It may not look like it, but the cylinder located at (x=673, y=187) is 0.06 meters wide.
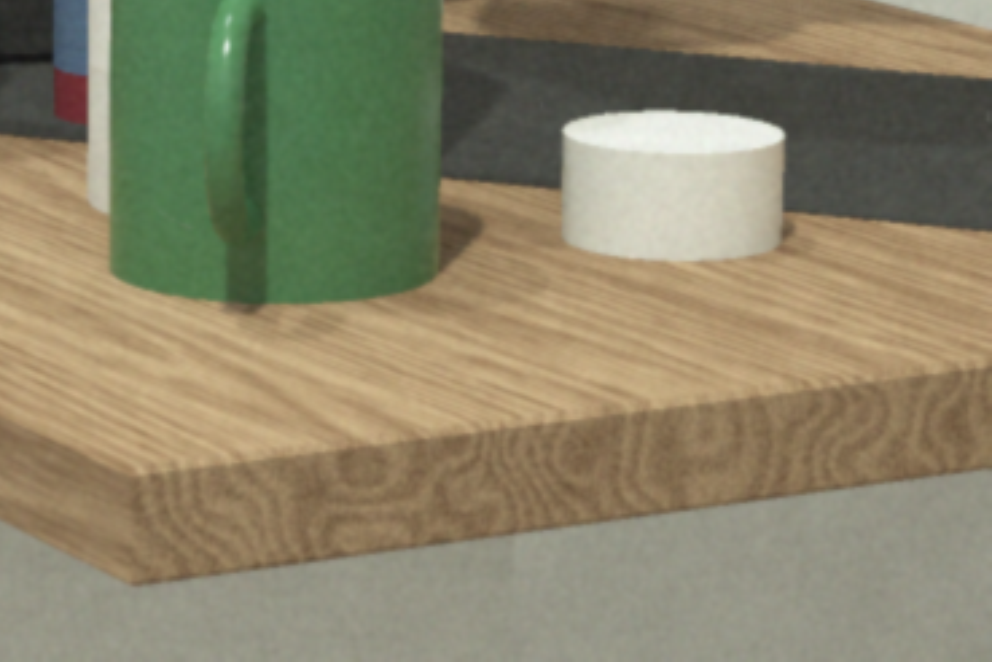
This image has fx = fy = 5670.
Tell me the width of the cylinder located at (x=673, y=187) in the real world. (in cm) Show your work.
Actual size ≈ 6.0 cm (from the question)
So the width is 6.0 cm.
